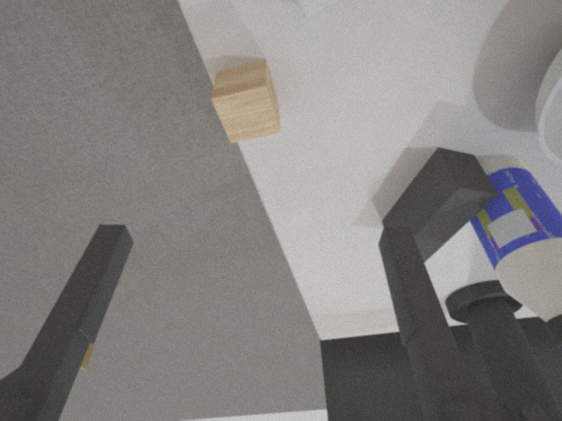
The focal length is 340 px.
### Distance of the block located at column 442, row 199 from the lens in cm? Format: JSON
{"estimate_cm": 24}

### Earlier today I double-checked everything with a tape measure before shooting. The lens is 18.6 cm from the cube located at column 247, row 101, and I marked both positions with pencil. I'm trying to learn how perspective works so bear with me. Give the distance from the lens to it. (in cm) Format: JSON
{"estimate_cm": 18.6}

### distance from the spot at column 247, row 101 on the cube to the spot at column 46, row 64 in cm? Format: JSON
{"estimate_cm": 88.8}

